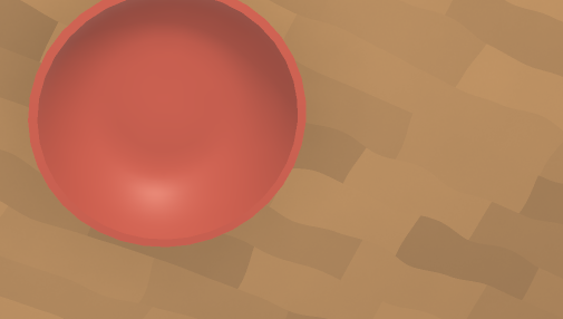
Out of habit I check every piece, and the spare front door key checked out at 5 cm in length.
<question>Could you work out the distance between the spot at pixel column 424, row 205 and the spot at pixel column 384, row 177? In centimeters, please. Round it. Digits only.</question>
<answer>2</answer>
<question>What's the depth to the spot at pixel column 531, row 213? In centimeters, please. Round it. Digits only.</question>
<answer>36</answer>
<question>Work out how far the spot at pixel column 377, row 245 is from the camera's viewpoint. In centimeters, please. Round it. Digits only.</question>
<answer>35</answer>
